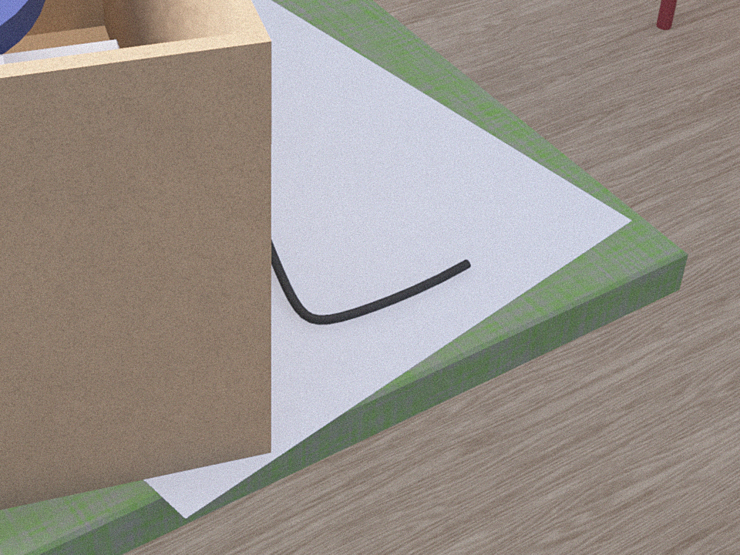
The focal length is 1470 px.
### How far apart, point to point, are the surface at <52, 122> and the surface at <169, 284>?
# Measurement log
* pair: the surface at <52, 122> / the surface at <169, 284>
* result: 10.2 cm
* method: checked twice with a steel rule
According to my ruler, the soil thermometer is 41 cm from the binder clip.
I get 10.2 cm.

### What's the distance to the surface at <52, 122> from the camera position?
The camera is 56.2 cm from the surface at <52, 122>.

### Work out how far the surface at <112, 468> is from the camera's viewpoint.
It's 69.8 cm away.

